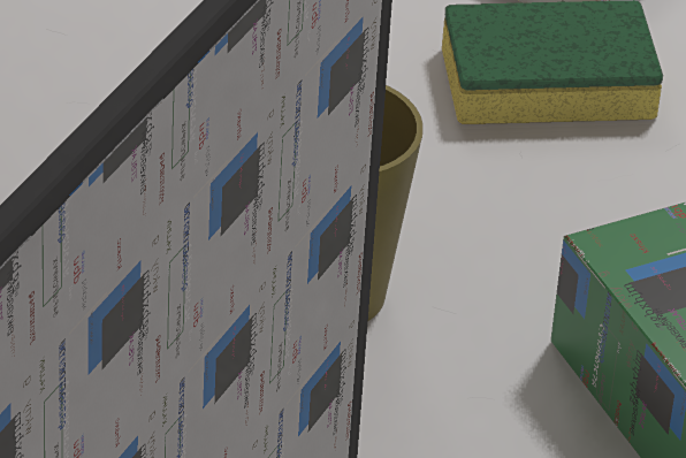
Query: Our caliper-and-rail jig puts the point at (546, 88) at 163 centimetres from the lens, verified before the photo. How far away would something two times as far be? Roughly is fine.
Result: 326 centimetres
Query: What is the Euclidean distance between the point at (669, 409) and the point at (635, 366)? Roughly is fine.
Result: Approximately 3 centimetres
